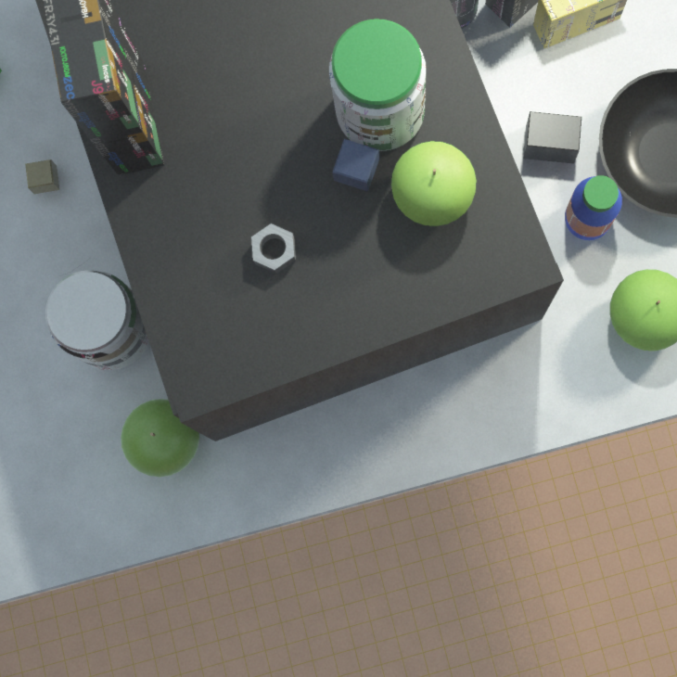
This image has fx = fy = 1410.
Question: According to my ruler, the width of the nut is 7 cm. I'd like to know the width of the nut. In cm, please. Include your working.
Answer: True span ≈ 7.0 cm, as given
Answer: 7.0 cm
